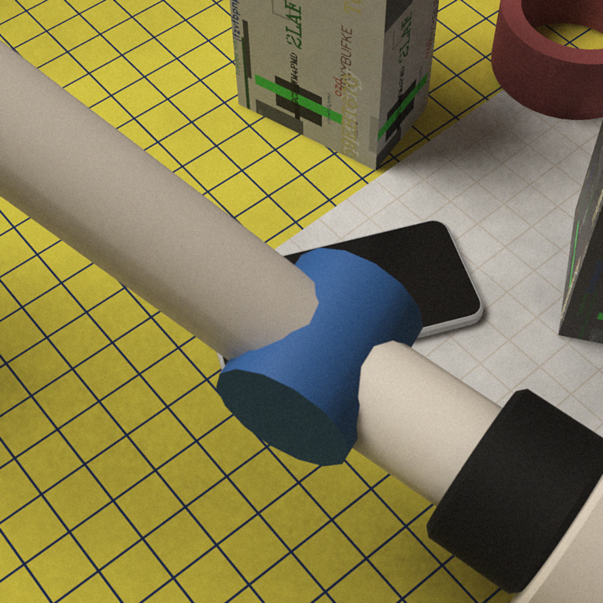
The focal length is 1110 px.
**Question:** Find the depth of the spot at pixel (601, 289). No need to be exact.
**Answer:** Approximately 0.57 metres.

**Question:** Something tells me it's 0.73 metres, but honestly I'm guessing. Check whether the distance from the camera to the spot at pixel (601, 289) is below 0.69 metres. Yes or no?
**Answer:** yes

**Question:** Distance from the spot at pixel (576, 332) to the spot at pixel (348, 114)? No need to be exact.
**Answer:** About 0.18 metres, straight-line.

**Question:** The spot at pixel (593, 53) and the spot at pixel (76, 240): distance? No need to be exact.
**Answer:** roughly 0.39 metres

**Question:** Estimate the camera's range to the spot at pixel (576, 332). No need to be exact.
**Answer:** Somewhere near 0.6 metres.

